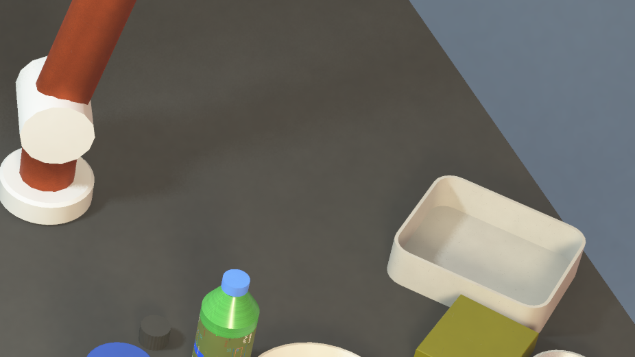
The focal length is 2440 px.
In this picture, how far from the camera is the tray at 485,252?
2.98 metres
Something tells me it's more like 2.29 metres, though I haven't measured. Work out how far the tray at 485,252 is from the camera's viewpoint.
2.98 metres
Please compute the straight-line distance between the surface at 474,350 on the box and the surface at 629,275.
1.19 metres
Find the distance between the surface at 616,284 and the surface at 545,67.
0.55 metres
